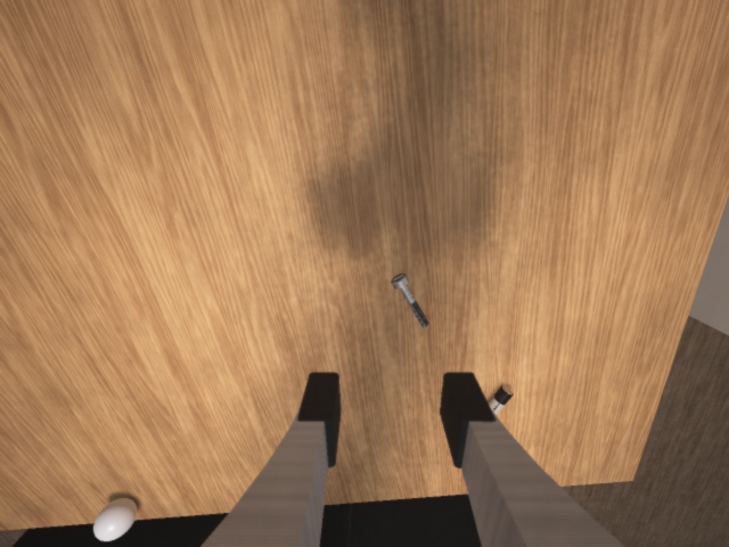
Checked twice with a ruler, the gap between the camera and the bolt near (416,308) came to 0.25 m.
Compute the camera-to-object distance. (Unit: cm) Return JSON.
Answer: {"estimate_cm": 25}
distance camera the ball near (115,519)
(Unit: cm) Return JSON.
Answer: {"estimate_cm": 34.2}
